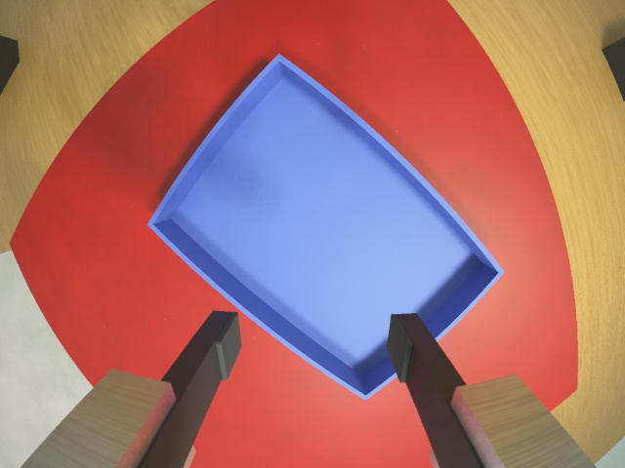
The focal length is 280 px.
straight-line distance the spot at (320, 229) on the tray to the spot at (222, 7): 9.5 inches.
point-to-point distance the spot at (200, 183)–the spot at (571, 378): 22.9 inches.
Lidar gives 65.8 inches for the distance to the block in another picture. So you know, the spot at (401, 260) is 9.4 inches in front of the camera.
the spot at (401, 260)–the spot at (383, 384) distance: 4.7 inches.
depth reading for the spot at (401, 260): 9.4 inches.
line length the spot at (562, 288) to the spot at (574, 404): 78.7 inches.
